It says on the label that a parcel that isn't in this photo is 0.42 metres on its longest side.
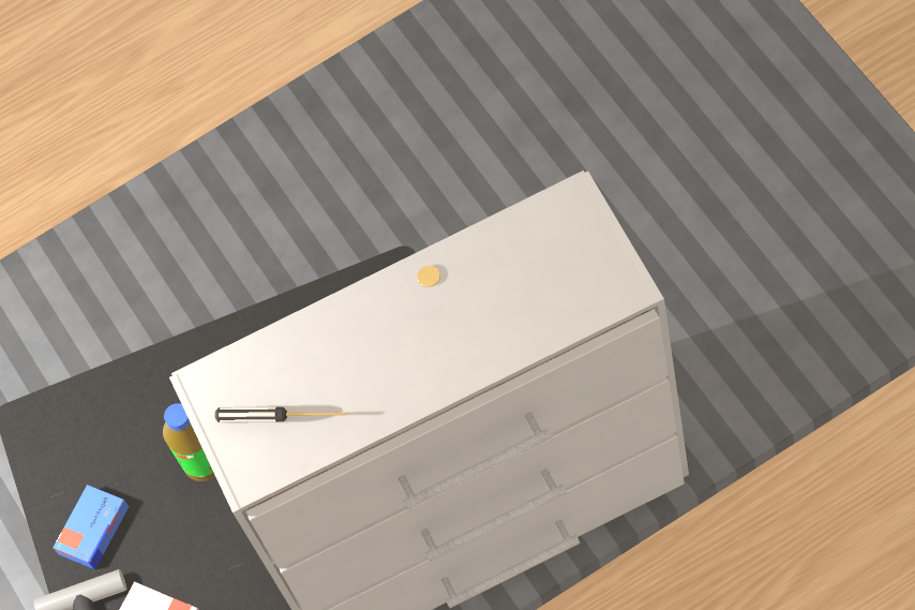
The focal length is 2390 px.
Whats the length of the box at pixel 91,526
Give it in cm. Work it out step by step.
Depth ≈ 292.8 cm
Edge pixels: (73, 559), (108, 493)
Span in pixels = sqrt((108 - 73)^2 + (559 - 493)^2) = 75 px
True span = depth * span in pixels / focal length = 292.8 * 75 / 2390 = 9.2 cm
